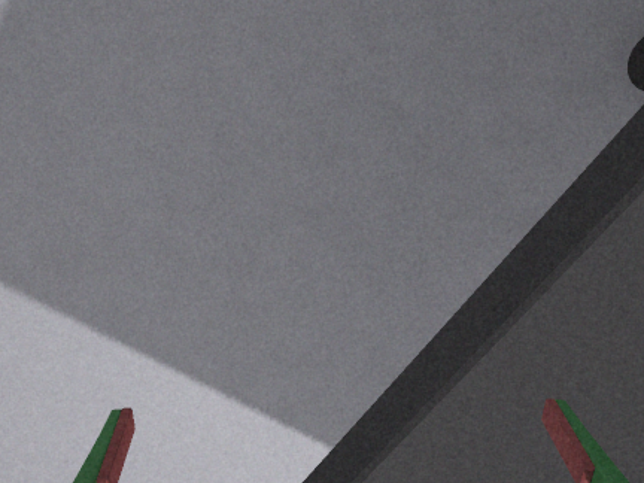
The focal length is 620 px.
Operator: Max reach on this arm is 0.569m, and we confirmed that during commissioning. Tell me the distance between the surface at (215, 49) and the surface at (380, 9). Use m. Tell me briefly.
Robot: About 0.243m.
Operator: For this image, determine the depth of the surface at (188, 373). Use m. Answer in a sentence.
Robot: Its depth is about 1.159m.
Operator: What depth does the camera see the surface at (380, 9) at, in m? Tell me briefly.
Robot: About 0.892m from the camera.
